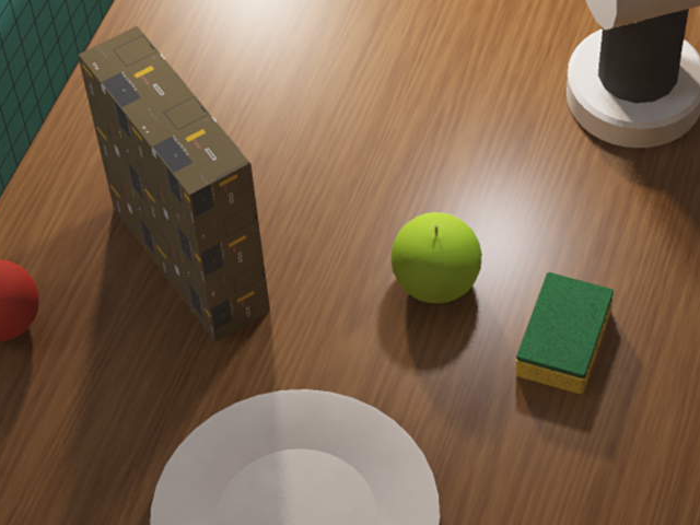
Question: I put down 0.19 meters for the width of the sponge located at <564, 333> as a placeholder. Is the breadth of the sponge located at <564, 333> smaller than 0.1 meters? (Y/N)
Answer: Y

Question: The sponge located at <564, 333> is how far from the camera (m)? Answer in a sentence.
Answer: The distance between the lens and the sponge located at <564, 333> is 1.56 meters.

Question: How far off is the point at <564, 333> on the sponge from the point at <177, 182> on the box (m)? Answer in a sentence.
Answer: The straight-line distance between the point at <177, 182> on the box and the point at <564, 333> on the sponge is 0.35 meters.

